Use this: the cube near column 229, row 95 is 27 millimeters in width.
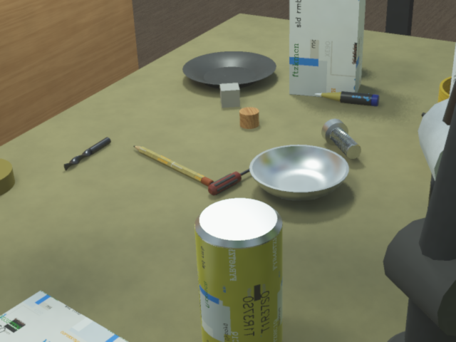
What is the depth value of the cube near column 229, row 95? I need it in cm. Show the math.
True span ≈ 2.7 cm (your figure)
Endpoints: (220, 95), (239, 95)
Span in pixels = 239 - 220 = 19 px
Focal length ≈ 730 px
Depth = focal length * true span / span in pixels = 730 * 2.7 / 19 = 103.7 cm
